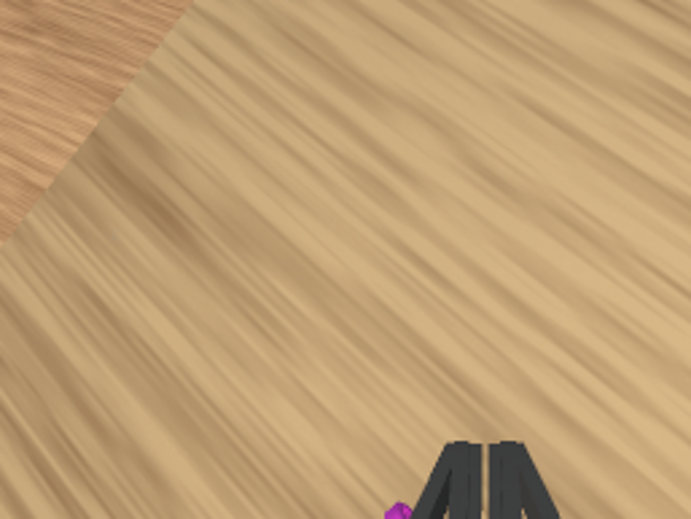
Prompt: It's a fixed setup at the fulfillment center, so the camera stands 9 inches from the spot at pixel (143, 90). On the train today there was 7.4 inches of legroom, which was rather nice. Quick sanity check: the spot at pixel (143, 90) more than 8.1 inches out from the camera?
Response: yes

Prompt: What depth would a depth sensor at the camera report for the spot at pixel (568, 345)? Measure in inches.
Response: 5.7 inches

